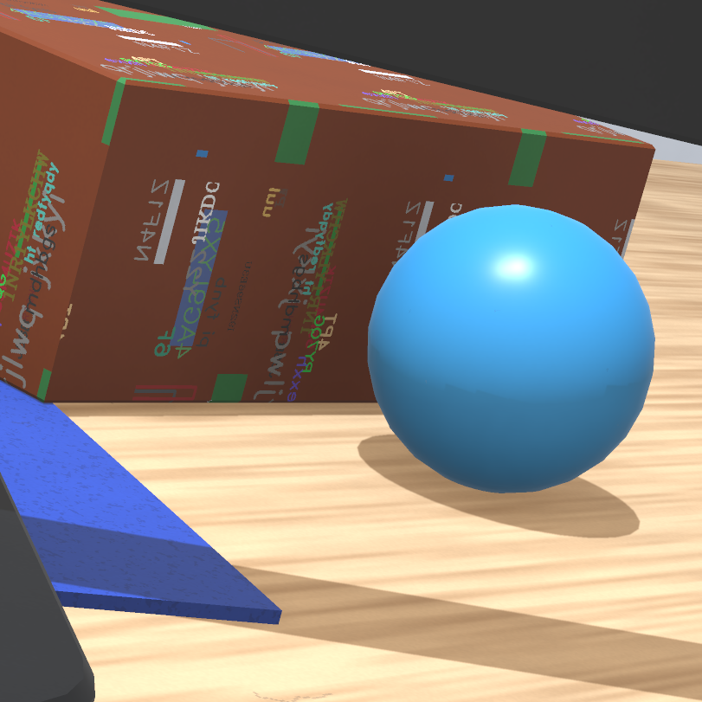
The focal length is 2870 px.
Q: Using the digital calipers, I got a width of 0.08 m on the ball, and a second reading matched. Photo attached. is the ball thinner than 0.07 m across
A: No.
